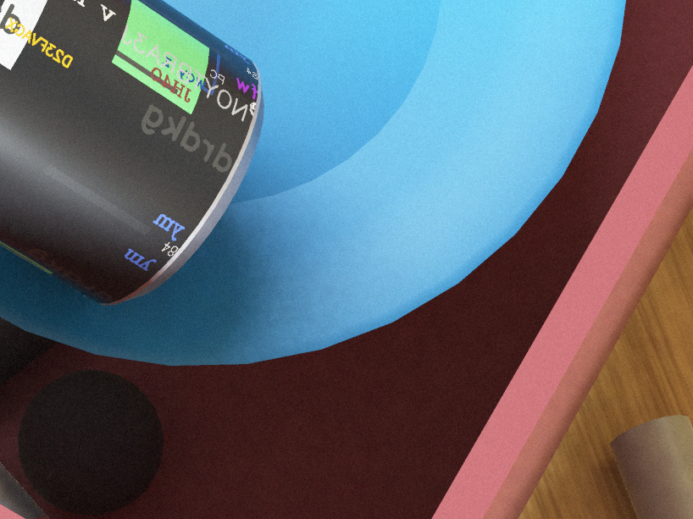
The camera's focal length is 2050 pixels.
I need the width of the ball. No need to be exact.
Roughly 4 cm.
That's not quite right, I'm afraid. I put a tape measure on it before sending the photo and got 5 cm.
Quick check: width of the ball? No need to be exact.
5 cm
